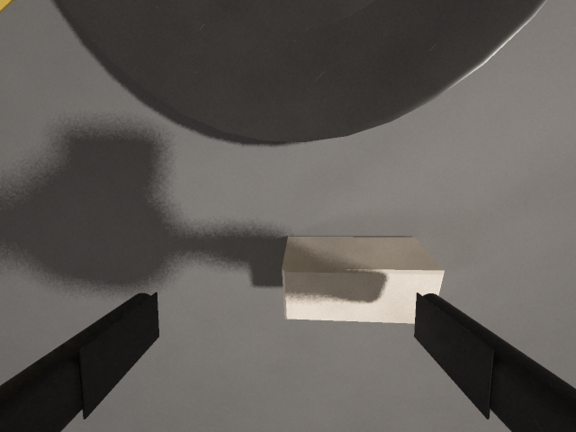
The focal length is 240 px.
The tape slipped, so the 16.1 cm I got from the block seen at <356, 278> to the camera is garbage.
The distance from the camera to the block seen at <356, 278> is 11.8 cm.
